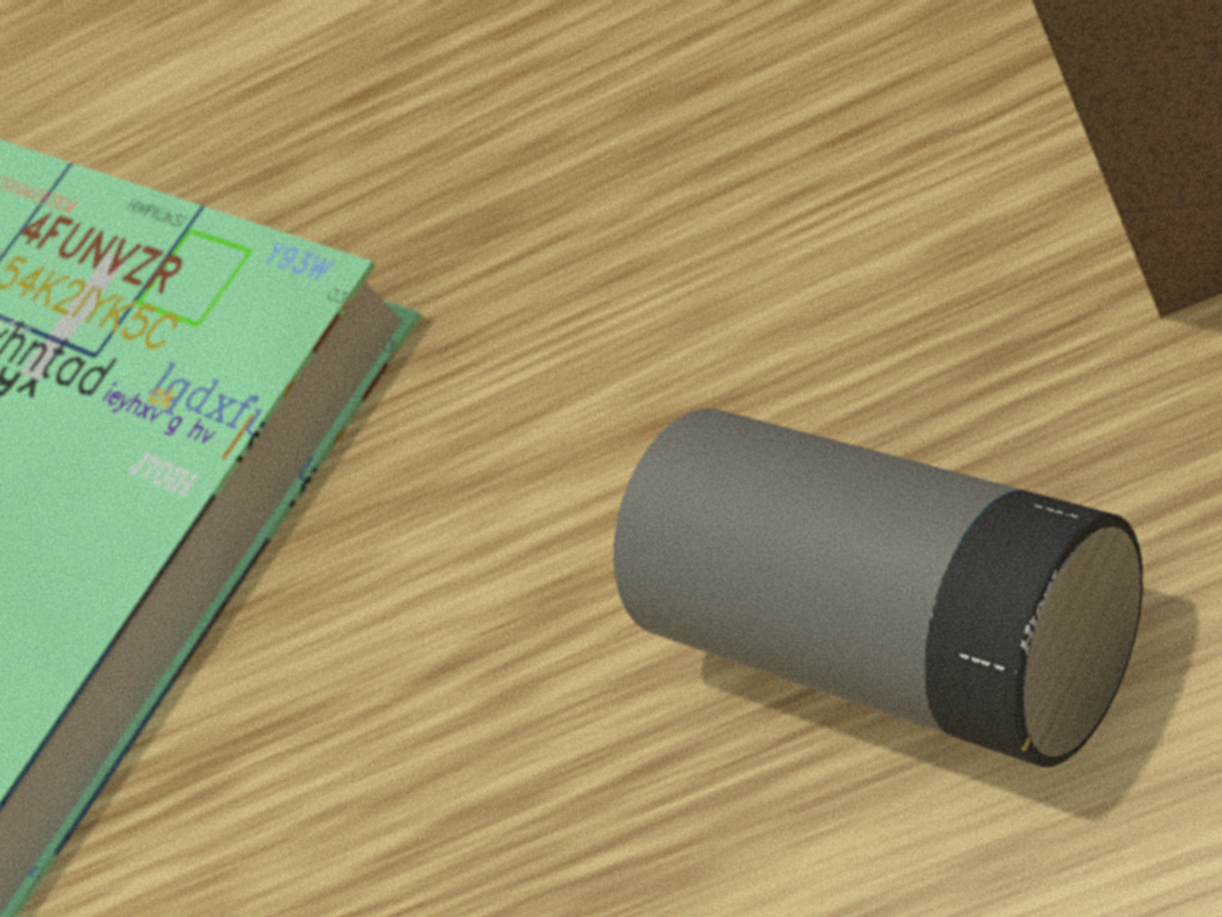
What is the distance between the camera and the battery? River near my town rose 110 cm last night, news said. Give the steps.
Physical size ≈ 5.5 cm
Edges: (618, 519), (1130, 654)
Size in pixels = √((1130 − 618)² + (654 − 519)²) = 529 px
Focal length ≈ 2000 px
Distance = focal length × physical size / size in pixels = 2000 × 5.5 / 529 = 20.8 cm
